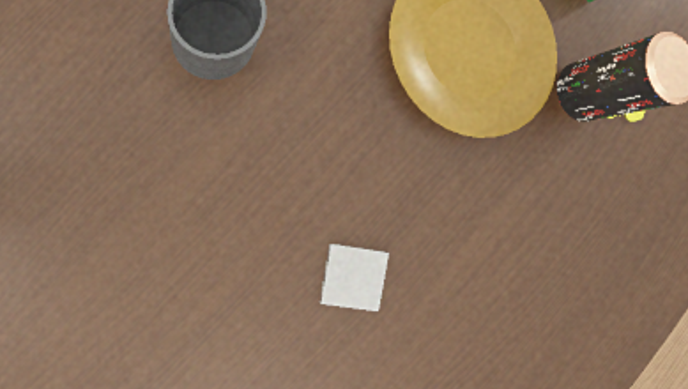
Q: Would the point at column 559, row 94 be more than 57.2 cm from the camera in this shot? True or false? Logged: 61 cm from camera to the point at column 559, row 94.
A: True
